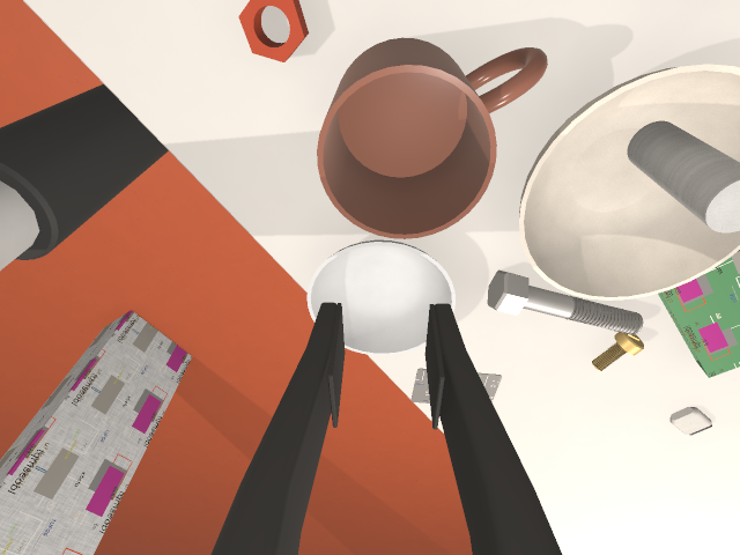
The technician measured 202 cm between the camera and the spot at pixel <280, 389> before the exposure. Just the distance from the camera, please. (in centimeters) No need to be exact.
202
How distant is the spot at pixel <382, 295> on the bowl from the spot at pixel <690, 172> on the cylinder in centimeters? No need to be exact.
29
